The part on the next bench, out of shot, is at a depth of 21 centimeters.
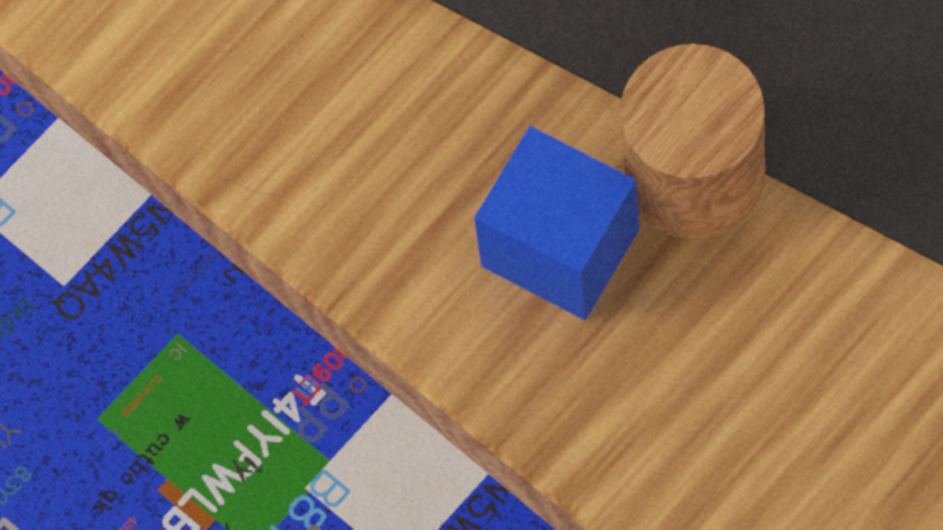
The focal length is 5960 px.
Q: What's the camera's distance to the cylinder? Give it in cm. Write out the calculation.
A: Physical size ≈ 3.6 cm
Edges: (623, 141), (763, 141)
Apparent size = 763 - 623 = 140 px
Distance from the camera = focal length · physical size / apparent size = 5960 · 3.6 / 140 = 153.3 cm
